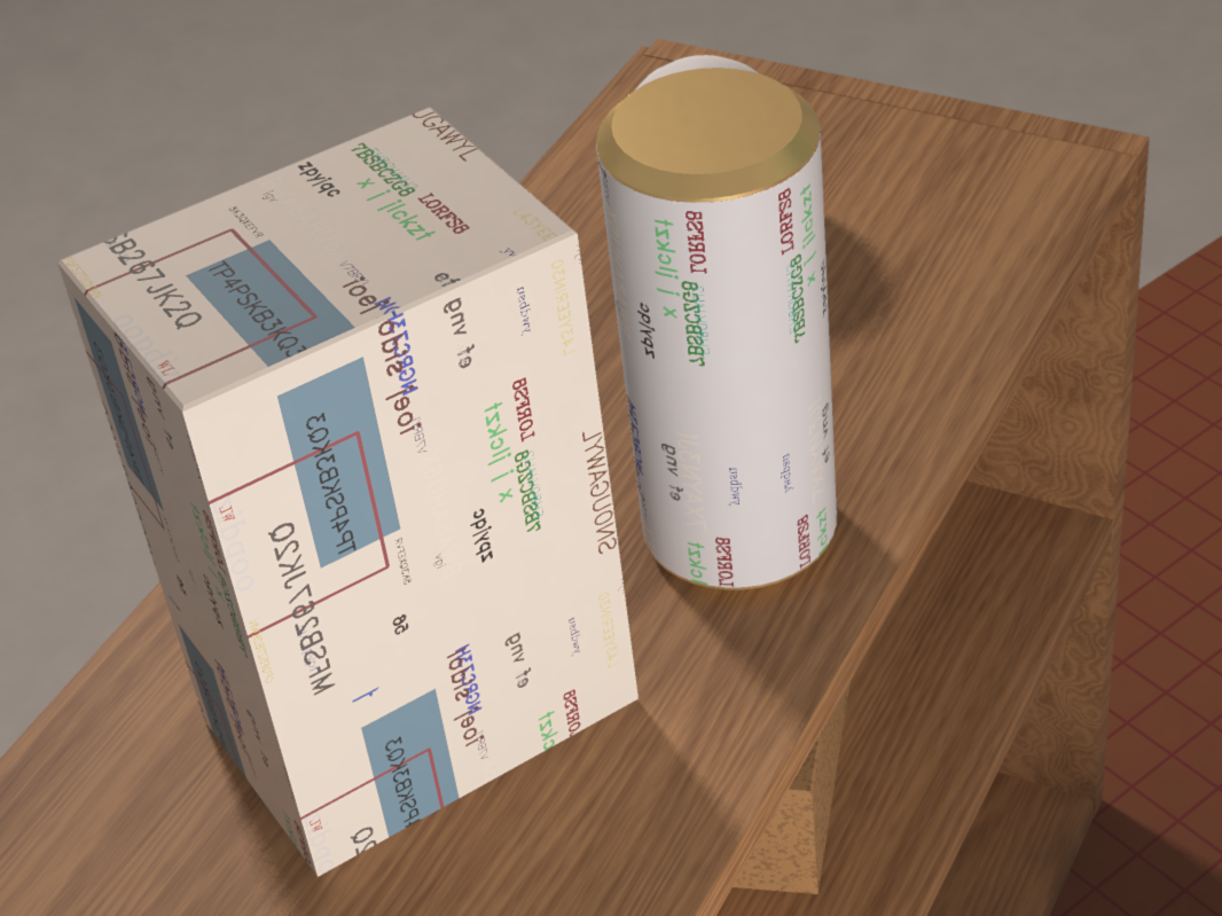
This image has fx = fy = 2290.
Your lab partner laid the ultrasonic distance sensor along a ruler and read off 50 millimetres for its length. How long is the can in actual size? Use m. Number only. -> 0.138
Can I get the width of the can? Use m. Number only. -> 0.051
